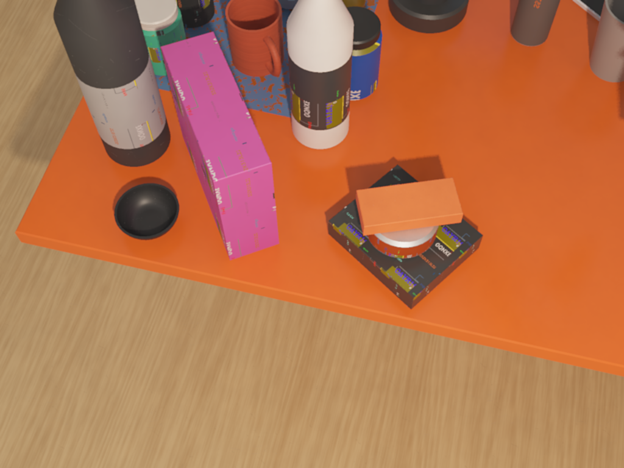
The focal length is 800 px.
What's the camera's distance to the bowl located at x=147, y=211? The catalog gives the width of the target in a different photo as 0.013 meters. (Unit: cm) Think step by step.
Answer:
Actual size ≈ 7.7 cm
Edges: (125, 233), (169, 189)
Size in the image = √((169 - 125)² + (233 - 189)²) = 62 px
Distance from the camera = focal length × actual size / size in the image = 800 × 7.7 / 62 = 99.4 cm
